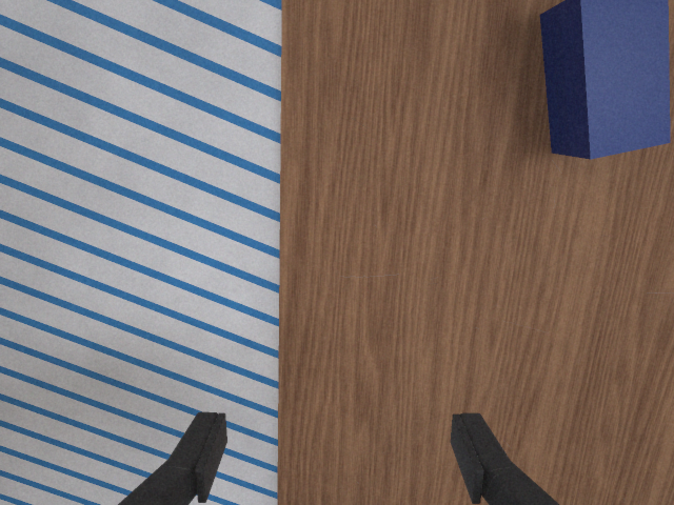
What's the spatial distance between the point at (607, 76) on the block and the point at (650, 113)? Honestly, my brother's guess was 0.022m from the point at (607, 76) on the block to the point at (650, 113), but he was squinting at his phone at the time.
approx. 0.024m

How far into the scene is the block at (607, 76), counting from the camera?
approx. 0.178m

